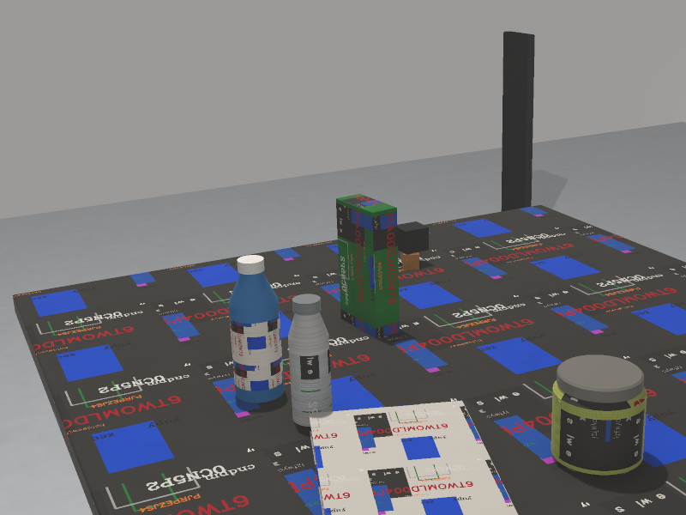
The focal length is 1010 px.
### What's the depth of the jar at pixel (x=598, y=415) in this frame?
946 mm

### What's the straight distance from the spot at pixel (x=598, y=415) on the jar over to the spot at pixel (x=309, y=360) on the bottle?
304 mm

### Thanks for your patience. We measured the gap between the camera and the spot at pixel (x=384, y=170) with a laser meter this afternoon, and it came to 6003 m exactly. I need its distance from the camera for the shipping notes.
I think there's been a mix-up: it looks like 6003 mm, not 6003 m.

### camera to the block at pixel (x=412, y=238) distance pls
1553 mm

